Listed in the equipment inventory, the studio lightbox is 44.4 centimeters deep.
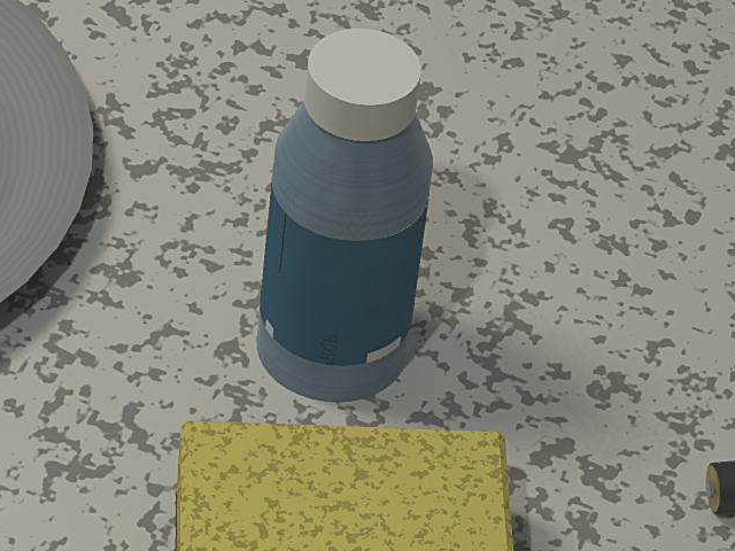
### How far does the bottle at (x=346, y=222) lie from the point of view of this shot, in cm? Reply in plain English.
Measured from the camera, the bottle at (x=346, y=222) is 100.4 centimeters away.

